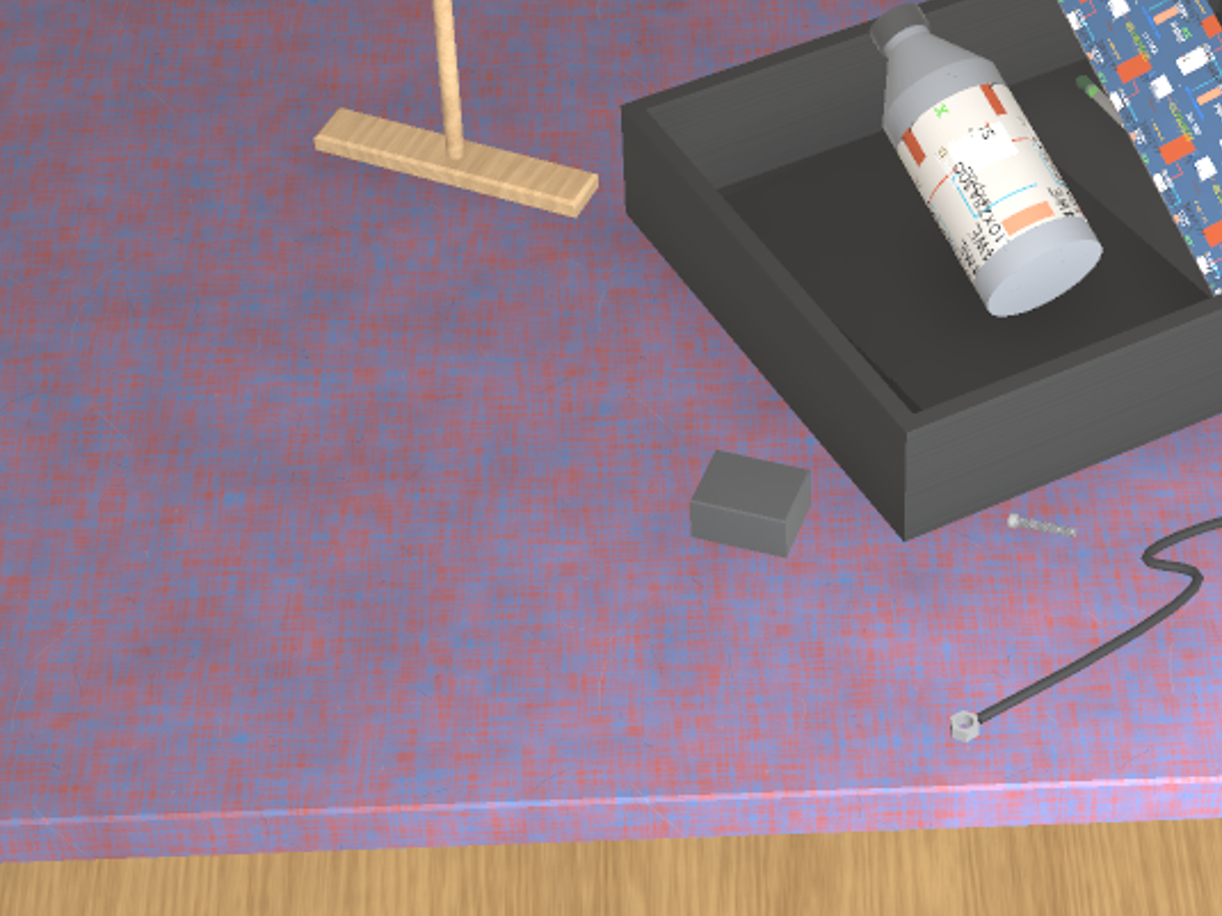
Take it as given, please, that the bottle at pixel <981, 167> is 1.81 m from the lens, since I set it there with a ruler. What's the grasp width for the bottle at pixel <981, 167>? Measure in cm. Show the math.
Distance: about 181.0 cm (from the question)
Edges: (916, 186), (1026, 122)
Apparent size = sqrt((1026 - 916)^2 + (186 - 122)^2) = 127 px
Focal length: about 3690 px
Actual size = distance * apparent size / focal length = 181.0 * 127 / 3690 = 6.2 cm
